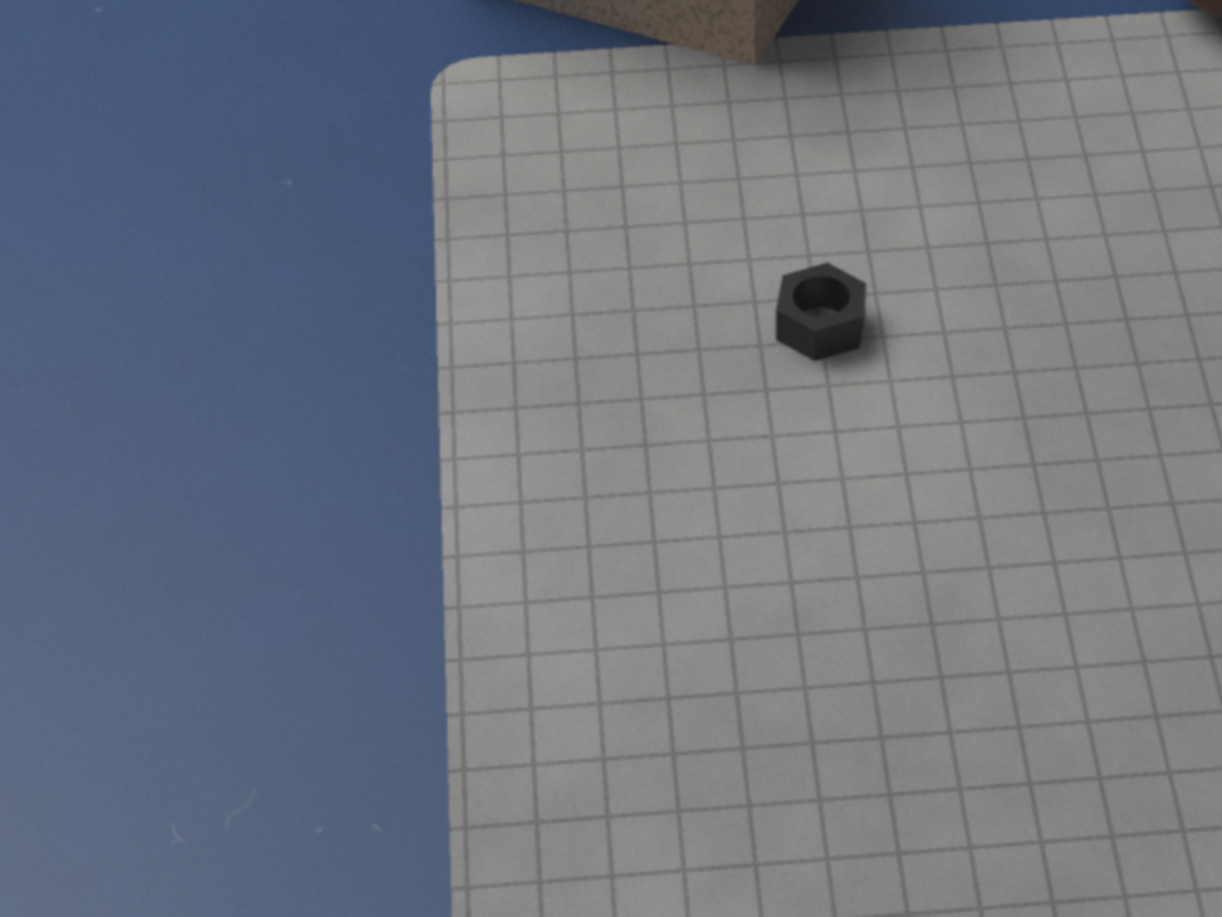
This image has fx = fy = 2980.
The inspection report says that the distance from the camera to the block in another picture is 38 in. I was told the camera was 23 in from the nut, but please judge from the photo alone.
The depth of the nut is 27 in.
